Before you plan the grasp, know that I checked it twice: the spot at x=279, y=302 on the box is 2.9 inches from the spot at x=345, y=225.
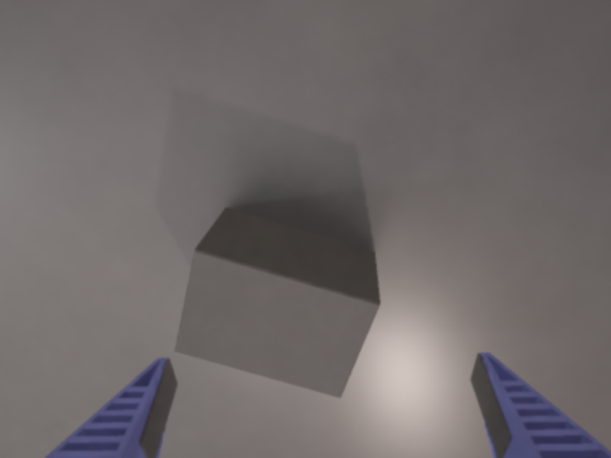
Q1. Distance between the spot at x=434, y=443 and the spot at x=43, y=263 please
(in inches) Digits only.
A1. 12.7

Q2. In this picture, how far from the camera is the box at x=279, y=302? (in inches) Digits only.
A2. 9.3

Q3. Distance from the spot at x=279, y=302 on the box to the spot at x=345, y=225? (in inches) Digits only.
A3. 2.9

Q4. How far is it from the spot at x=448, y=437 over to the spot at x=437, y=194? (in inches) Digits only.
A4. 8

